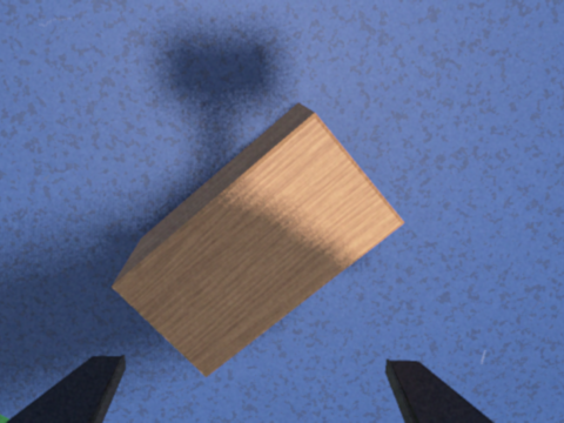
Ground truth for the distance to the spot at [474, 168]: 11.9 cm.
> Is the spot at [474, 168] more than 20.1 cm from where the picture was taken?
No
